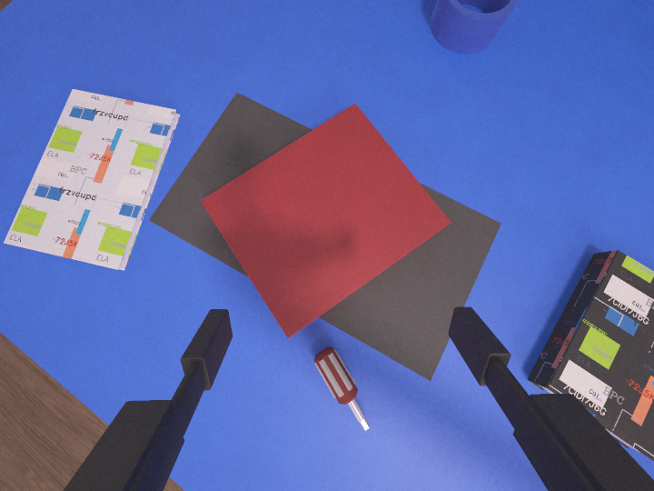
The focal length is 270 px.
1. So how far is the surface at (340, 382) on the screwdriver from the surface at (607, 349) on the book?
Measured in 3D, the distance from the surface at (340, 382) on the screwdriver to the surface at (607, 349) on the book is 0.275 m.
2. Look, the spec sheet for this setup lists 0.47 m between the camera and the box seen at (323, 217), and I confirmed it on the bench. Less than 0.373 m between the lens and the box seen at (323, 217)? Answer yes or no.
no
